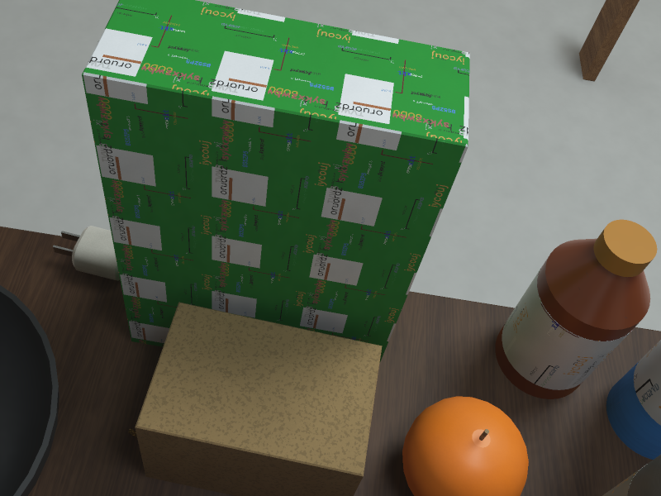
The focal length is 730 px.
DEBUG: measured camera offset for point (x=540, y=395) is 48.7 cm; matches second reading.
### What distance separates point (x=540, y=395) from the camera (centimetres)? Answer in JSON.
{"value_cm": 48.7}

